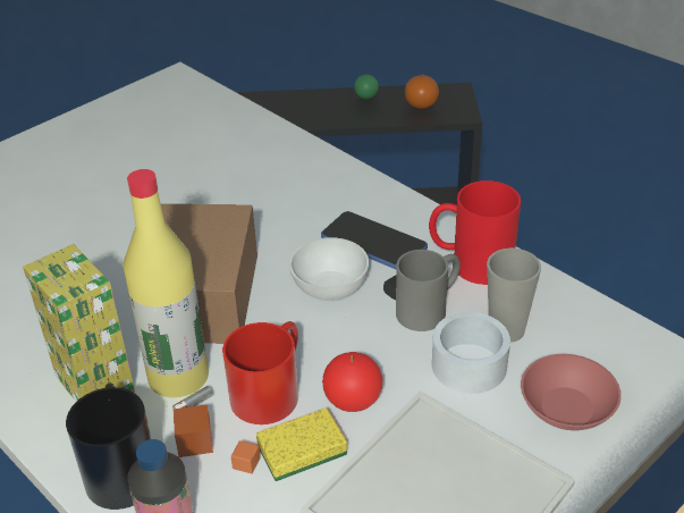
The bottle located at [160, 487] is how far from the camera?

approx. 99.5 cm

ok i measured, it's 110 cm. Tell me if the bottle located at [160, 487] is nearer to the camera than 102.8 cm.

no

